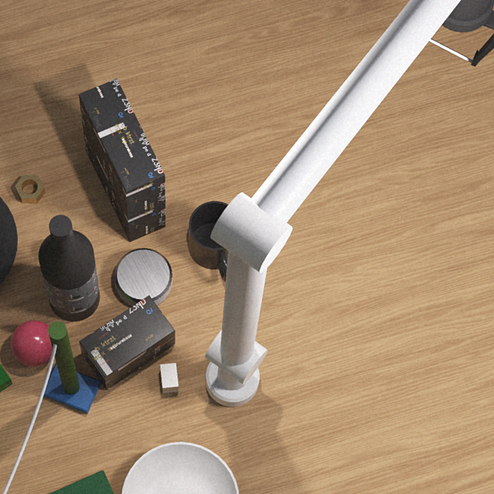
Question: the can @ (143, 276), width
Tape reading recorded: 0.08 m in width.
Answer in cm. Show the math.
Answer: Physical size = 8.0 cm (given)
There's nothing to calculate: the width is 8.0 cm.
